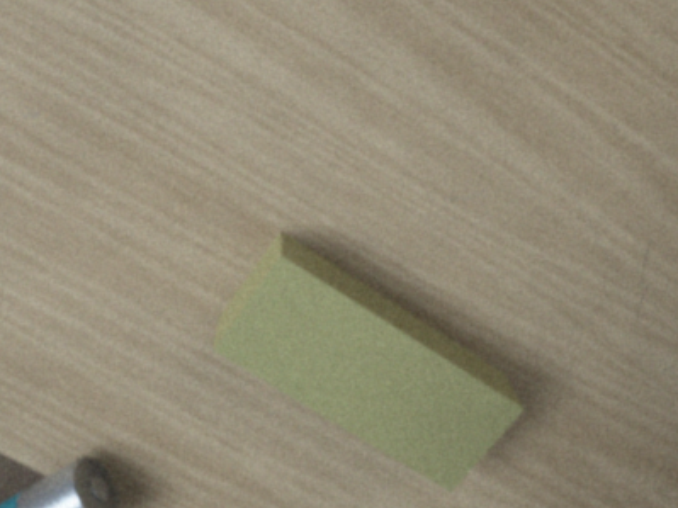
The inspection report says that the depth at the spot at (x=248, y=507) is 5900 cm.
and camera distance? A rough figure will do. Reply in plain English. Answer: Roughly 28 cm. The 5900 cm figure must have the wrong number or unit.
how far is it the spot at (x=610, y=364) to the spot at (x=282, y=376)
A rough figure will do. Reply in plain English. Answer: Roughly 12 cm.
